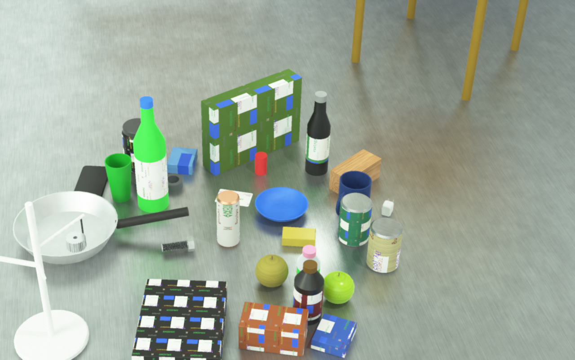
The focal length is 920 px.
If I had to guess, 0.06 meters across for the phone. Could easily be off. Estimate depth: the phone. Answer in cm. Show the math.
True size ~ 7.4 cm
Edges: (79, 176), (106, 182)
Apparent size = sqrt((106 - 79)**2 + (182 - 176)**2) = 28 px
Distance from the camera = focal length * true size / apparent size = 920 * 7.4 / 28 = 243.1 cm
